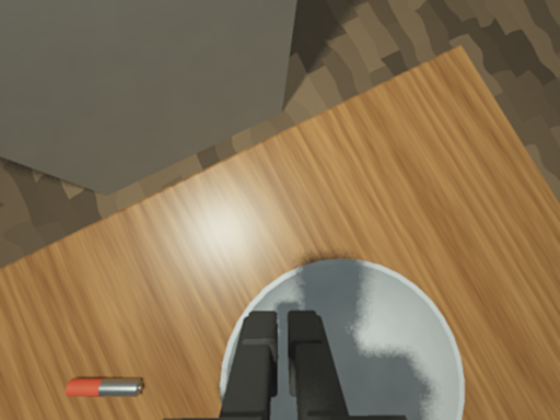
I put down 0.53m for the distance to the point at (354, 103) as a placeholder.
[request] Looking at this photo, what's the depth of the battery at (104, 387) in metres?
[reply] 0.203m.
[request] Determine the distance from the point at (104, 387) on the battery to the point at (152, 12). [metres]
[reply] 0.414m.
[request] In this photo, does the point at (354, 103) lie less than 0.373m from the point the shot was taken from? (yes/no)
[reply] Yes.
